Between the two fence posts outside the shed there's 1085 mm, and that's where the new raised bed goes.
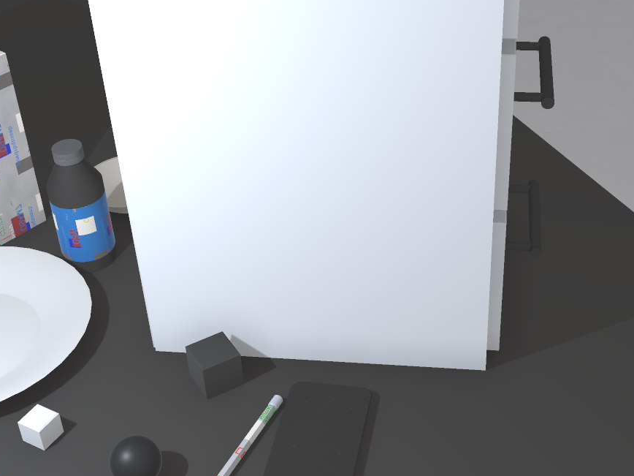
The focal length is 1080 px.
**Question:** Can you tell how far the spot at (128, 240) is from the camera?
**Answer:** 1179 mm

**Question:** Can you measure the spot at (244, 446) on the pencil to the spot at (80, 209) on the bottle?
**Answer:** 319 mm

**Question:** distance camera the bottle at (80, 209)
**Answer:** 1089 mm

